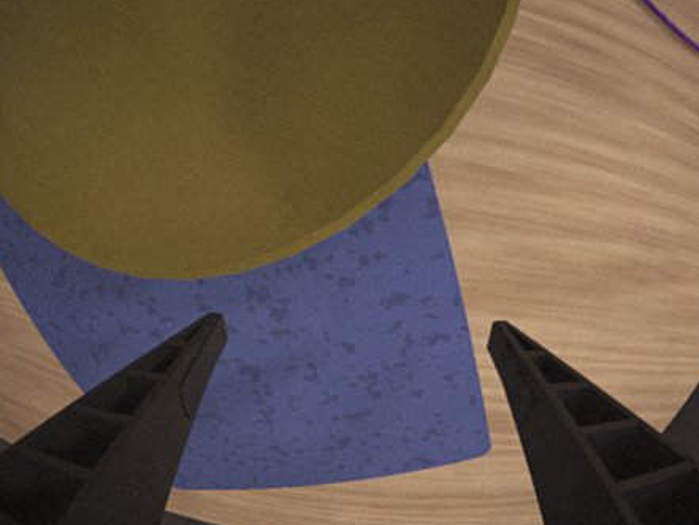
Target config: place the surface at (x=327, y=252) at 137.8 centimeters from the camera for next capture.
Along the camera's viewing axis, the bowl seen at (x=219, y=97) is 12.6 centimeters out.
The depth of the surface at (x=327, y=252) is 15.7 centimeters.
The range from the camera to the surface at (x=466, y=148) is 13.4 centimeters.
